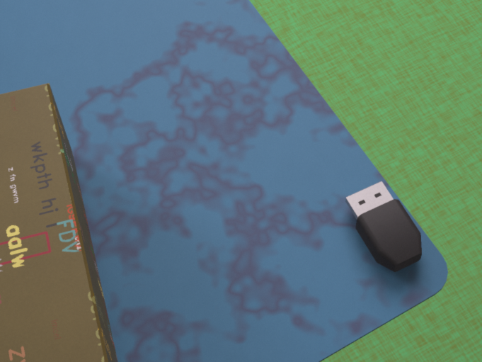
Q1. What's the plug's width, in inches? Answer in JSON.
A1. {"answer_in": 0.7}

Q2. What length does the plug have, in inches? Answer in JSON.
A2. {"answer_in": 1.2}

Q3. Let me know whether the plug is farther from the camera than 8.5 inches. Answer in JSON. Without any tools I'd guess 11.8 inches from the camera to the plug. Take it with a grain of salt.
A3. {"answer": true}

